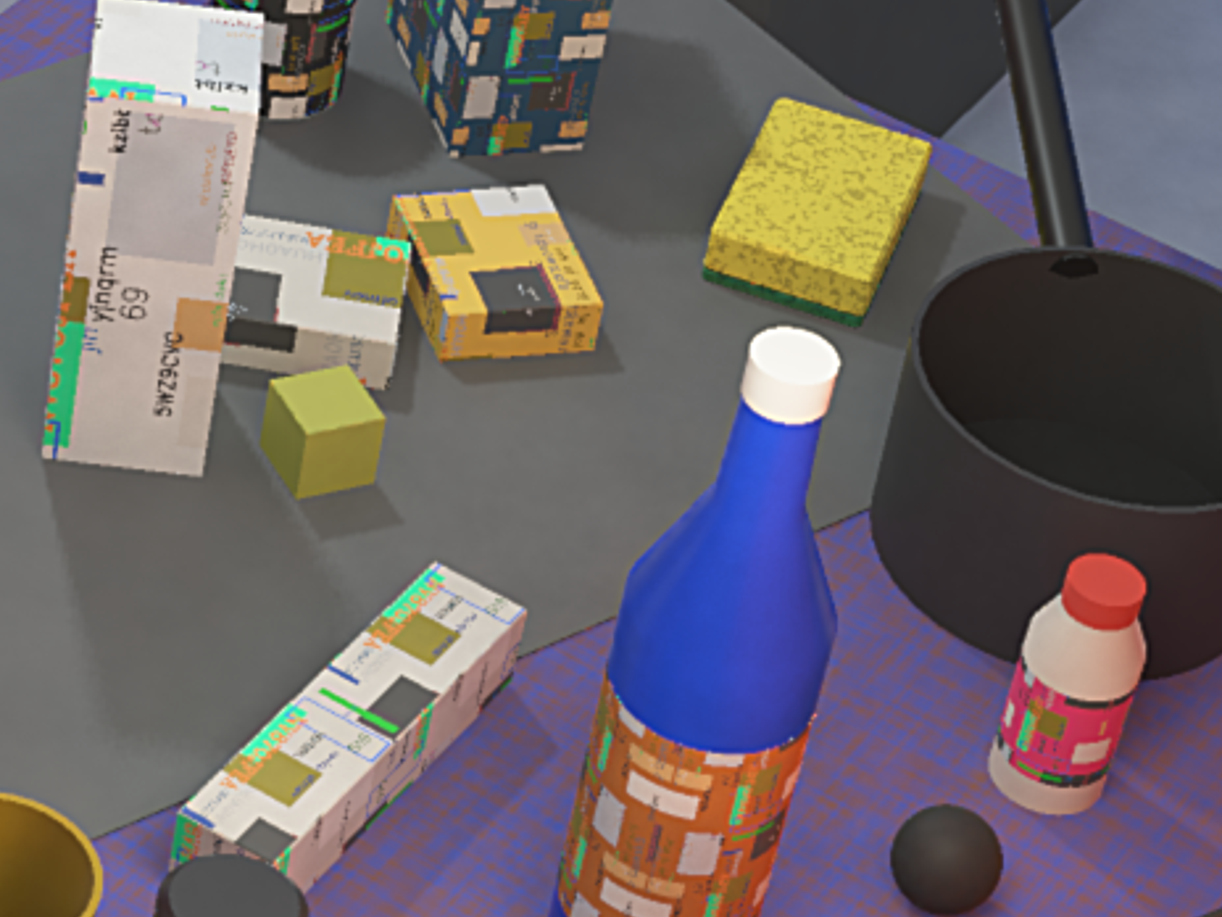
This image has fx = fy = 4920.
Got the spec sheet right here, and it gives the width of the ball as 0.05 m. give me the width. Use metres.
0.05 m
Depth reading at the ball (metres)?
2.21 m
